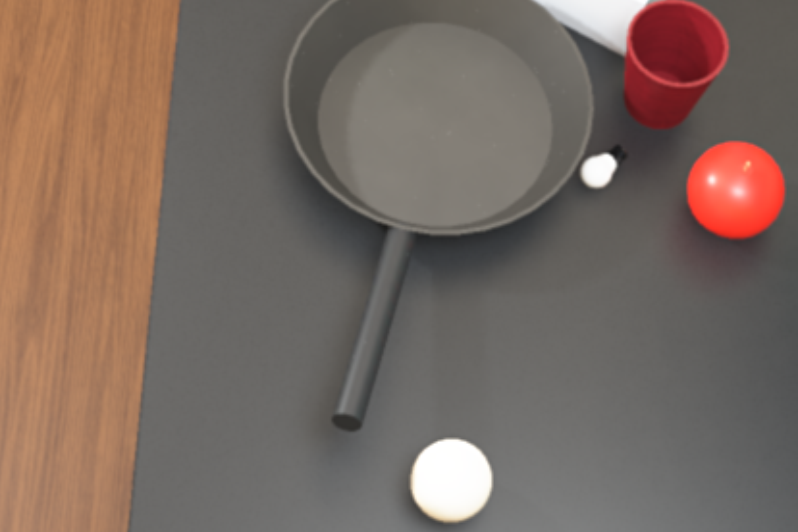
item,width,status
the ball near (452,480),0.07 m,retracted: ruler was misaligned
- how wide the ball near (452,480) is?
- 0.05 m
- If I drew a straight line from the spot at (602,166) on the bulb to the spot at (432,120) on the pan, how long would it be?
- 0.14 m
